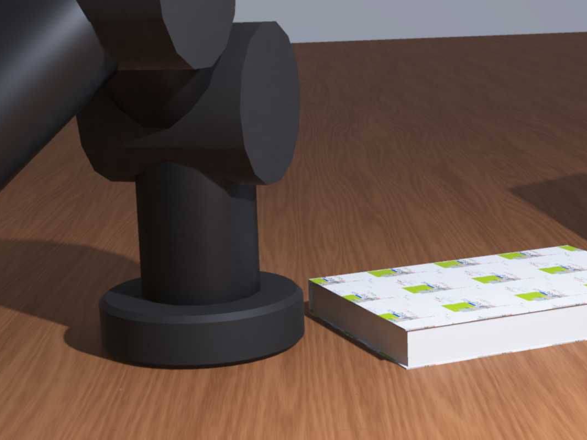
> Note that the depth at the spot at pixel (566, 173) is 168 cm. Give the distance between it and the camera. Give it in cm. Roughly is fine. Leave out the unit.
168
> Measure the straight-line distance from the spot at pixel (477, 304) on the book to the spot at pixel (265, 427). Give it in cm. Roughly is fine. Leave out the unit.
23
